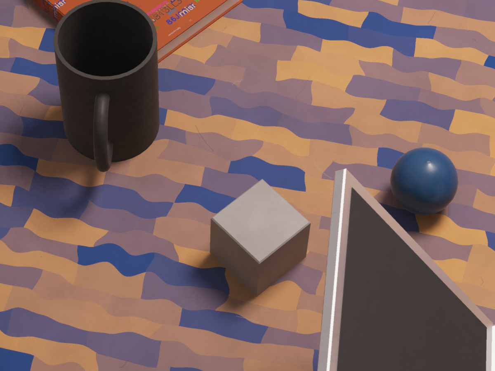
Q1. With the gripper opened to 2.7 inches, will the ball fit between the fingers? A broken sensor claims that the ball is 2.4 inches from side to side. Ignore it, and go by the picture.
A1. Yep

